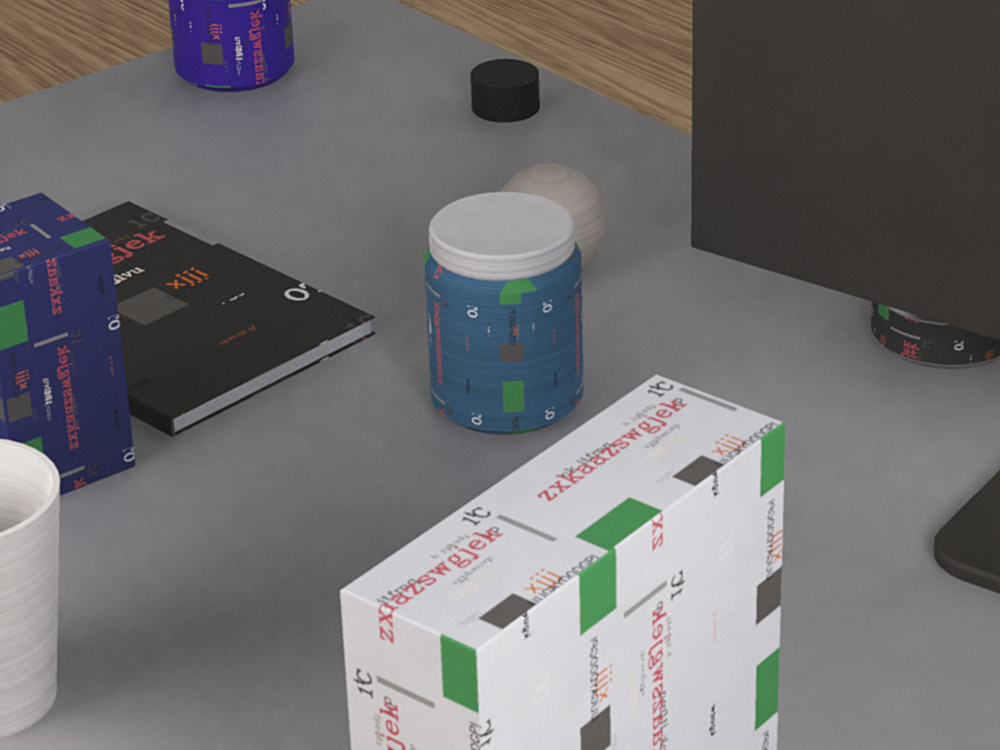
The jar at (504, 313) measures 0.3 ft across.
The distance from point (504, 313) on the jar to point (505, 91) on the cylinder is 1.3 ft.
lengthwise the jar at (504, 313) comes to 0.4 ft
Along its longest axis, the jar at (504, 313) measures 0.4 ft.
